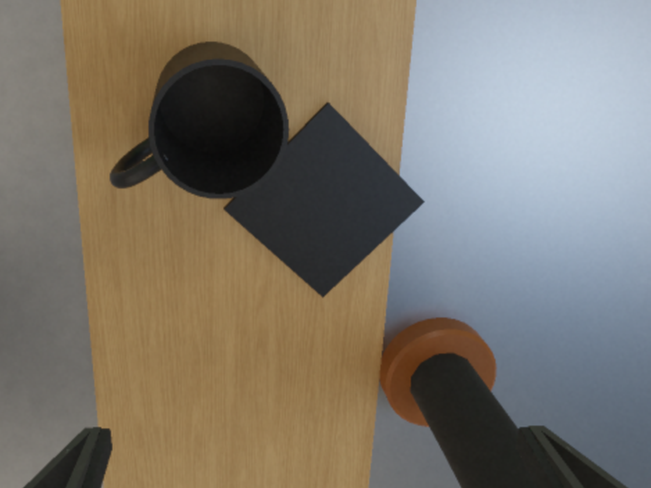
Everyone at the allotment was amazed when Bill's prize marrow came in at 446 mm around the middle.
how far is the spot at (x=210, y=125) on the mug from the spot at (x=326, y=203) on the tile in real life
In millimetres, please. 99
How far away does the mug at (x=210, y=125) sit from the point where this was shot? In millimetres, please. 457
